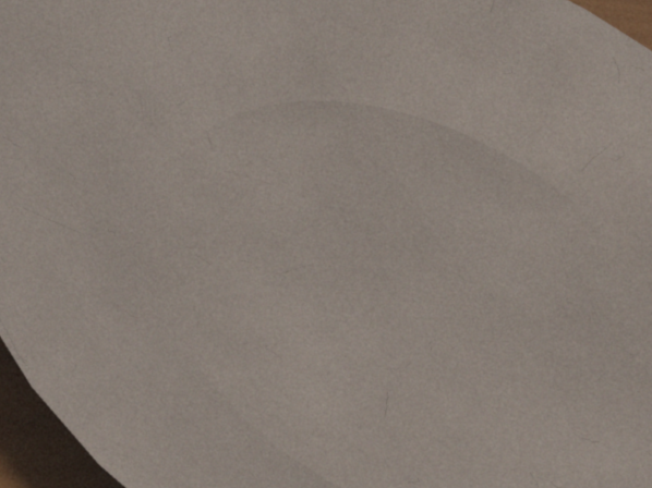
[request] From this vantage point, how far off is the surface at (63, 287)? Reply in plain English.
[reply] The z-distance from the camera to the surface at (63, 287) is 333 millimetres.
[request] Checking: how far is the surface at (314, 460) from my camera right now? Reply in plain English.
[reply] The camera depth at the surface at (314, 460) is 340 millimetres.
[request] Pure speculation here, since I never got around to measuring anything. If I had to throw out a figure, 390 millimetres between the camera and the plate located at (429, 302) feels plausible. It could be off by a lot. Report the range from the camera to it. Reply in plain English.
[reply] Relative to the camera, the plate located at (429, 302) sits at a depth of 378 millimetres.
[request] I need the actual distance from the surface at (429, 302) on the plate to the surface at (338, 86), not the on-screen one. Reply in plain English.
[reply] The direct distance between the surface at (429, 302) on the plate and the surface at (338, 86) works out to 55 millimetres.
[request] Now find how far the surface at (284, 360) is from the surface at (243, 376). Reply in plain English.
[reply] Measured point to point, the surface at (243, 376) and the surface at (284, 360) are 9 millimetres apart.
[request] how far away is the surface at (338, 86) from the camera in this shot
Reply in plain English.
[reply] The range from the camera to the surface at (338, 86) is 411 millimetres.
